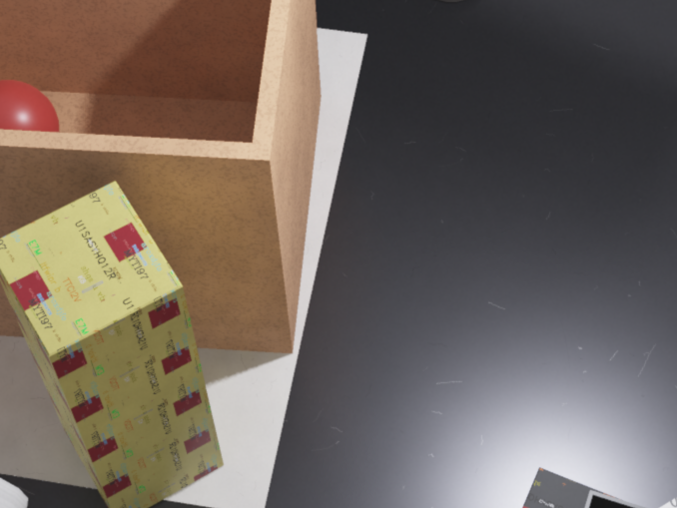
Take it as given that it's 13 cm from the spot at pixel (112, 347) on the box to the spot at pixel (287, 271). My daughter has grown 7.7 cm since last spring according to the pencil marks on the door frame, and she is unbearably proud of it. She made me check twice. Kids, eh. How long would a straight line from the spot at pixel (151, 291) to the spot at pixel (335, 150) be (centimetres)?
24
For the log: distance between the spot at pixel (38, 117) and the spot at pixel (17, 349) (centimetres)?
11
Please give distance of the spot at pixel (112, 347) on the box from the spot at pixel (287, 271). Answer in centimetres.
13
